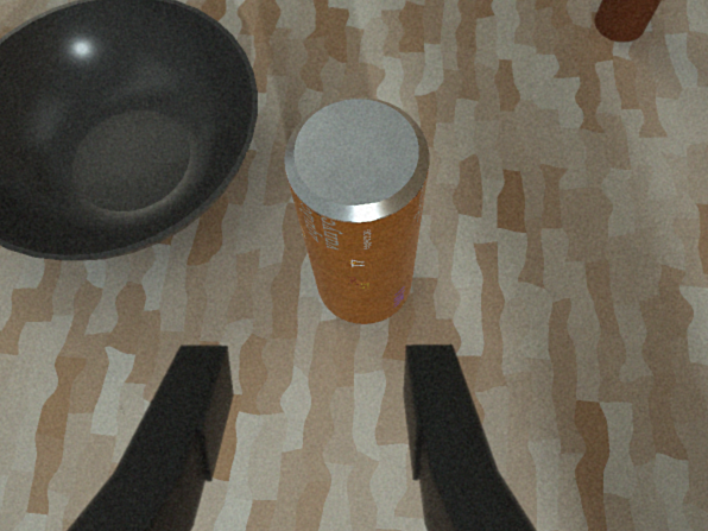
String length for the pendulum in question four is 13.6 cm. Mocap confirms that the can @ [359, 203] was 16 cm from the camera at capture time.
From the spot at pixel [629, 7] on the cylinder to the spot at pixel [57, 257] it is 27.6 cm.
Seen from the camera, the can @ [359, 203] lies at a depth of 16 cm.
